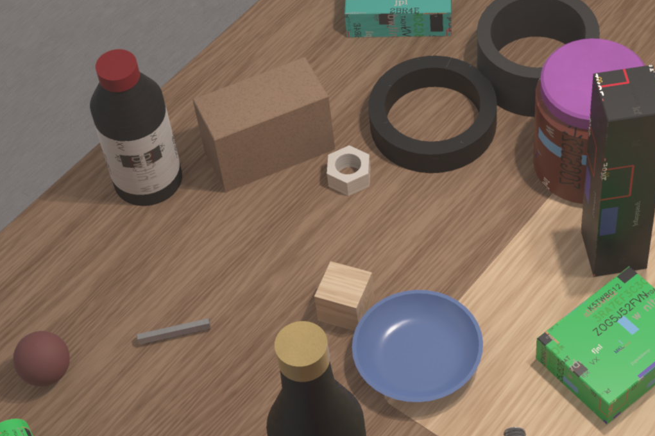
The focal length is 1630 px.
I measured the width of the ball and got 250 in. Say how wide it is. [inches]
That 250 in doesn't fit this picture. I'd estimate 1.5 in.
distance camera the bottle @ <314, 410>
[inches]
37.4 in.
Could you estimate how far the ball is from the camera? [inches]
45.2 in.
